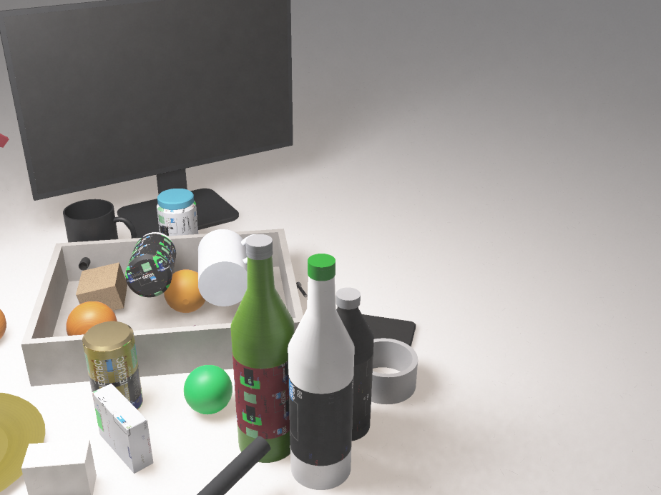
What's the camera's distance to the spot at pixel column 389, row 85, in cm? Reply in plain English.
The spot at pixel column 389, row 85 sits 240.1 cm from the camera.
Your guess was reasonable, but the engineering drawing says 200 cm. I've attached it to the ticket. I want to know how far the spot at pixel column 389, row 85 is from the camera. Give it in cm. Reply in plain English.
The range from the camera to the spot at pixel column 389, row 85 is 200 cm.
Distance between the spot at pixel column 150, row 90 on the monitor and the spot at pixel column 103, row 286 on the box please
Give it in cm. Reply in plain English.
A straight line from the spot at pixel column 150, row 90 on the monitor to the spot at pixel column 103, row 286 on the box would be 34.6 cm long.
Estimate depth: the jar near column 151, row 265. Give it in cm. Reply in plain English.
The z-distance from the camera to the jar near column 151, row 265 is 95.6 cm.
